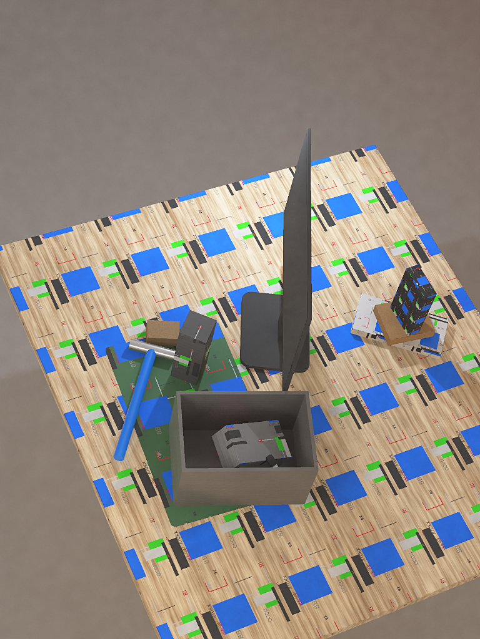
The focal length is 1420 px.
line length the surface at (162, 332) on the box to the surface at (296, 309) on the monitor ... 41 centimeters
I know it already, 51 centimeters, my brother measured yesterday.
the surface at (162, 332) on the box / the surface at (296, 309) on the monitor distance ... 51 centimeters
